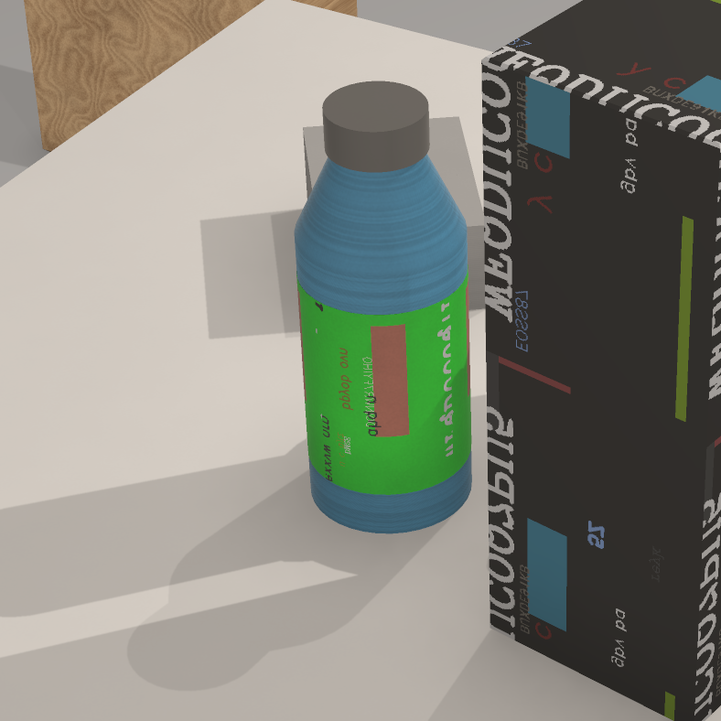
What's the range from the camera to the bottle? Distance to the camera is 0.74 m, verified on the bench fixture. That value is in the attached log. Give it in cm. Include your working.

Depth = 74.0 cm (from the question)
There's nothing to calculate: the depth is 74.0 cm.
